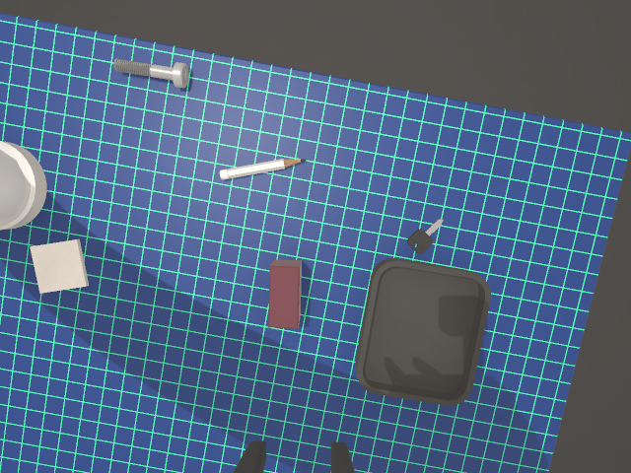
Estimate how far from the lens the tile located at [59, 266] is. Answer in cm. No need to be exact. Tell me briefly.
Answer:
Around 43 centimetres.
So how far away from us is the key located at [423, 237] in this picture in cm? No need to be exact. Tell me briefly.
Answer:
I'd estimate 42 centimetres.
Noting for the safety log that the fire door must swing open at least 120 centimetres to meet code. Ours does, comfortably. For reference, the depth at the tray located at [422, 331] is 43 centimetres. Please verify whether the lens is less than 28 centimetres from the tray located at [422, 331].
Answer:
nope
